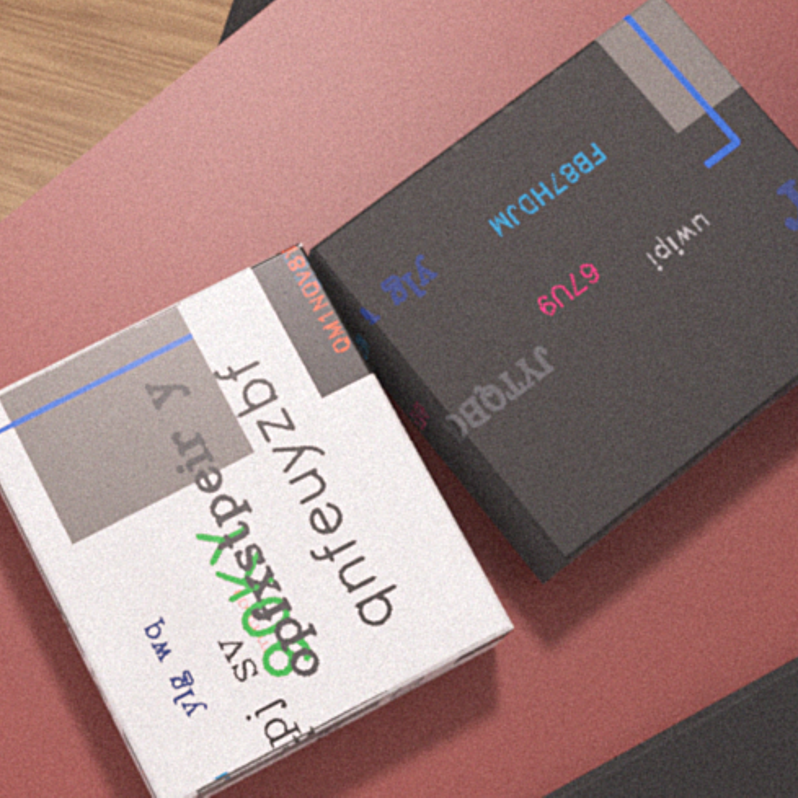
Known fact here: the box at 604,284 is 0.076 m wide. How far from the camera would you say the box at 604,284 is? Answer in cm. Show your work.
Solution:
True span: about 7.6 cm (as stated)
Endpoints: (415, 425), (784, 135)
Span in pixels = sqrt((784 - 415)^2 + (425 - 135)^2) = 469 px
Focal length: about 2420 px
Depth = focal length * true span / span in pixels = 2420 * 7.6 / 469 = 39.2 cm
